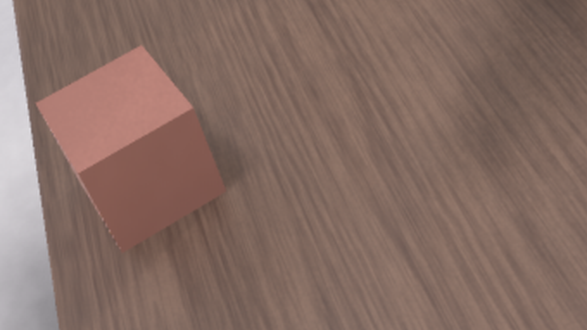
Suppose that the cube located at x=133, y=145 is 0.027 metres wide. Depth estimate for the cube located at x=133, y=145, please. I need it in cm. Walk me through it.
Physical span ≈ 2.7 cm (as stated)
Edges: (78, 178), (194, 111)
Span in the image = √((194 − 78)² + (178 − 111)²) = 134 px
Focal length ≈ 930 px
Distance from the camera = focal length × physical span / span in the image = 930 × 2.7 / 134 = 18.7 cm
